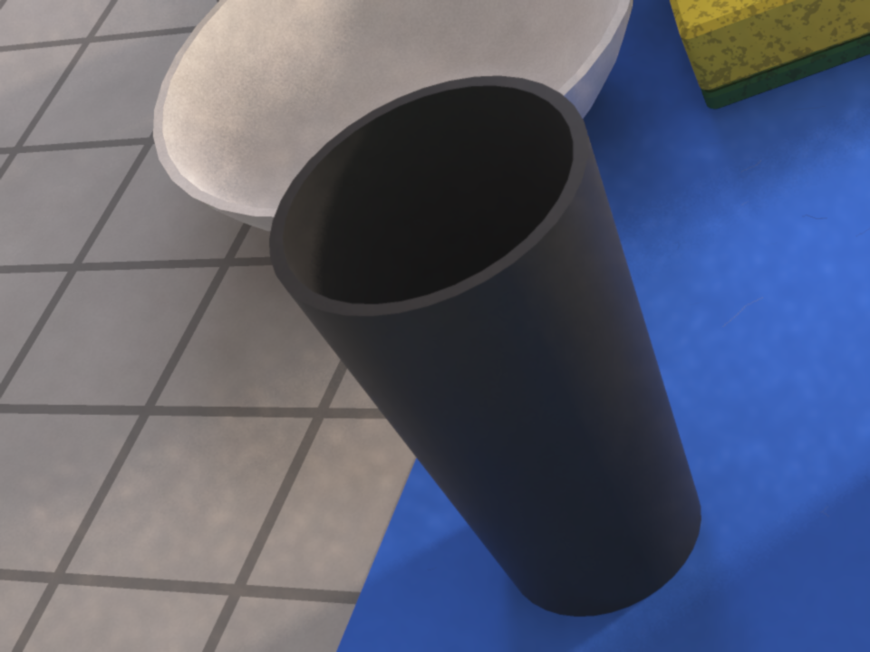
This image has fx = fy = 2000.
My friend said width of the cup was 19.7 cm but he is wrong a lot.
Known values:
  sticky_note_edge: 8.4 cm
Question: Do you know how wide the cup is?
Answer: about 5.8 cm

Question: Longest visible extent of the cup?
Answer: about 12.1 cm

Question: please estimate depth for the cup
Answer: about 37.5 cm

